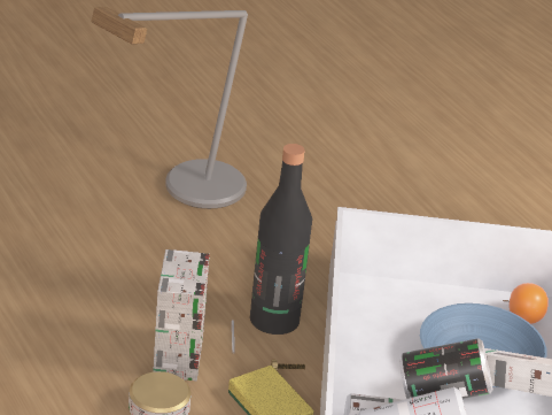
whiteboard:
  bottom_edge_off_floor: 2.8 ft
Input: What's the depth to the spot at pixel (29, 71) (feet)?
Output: I'd estimate 9.2 ft.
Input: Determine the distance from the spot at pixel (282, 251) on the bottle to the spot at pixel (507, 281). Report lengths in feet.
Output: It's about 1.4 ft.
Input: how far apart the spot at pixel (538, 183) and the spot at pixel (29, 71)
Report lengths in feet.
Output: I'd say 3.2 ft.
